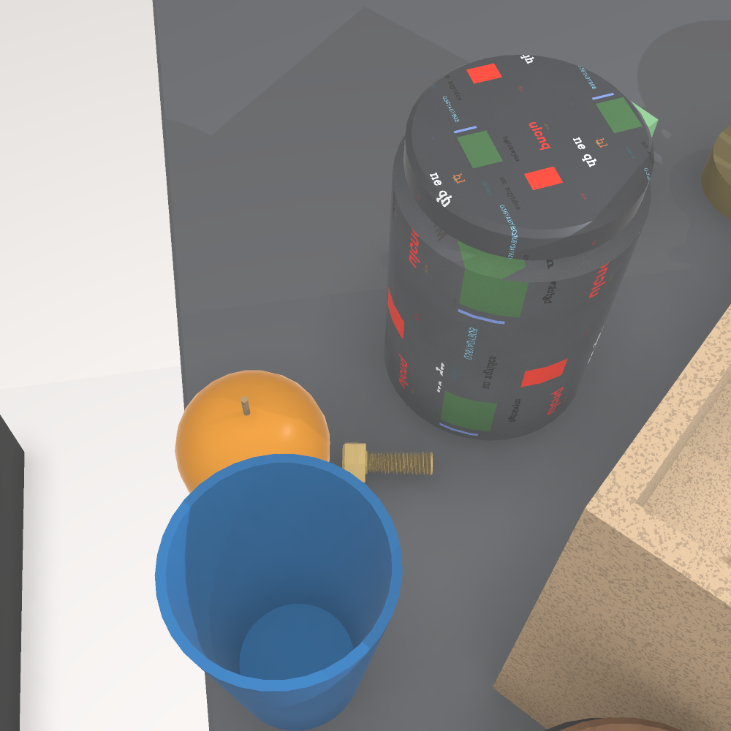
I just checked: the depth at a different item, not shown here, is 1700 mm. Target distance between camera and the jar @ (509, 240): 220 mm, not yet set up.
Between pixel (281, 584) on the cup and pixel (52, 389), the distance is 872 mm.
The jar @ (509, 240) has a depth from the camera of 305 mm.
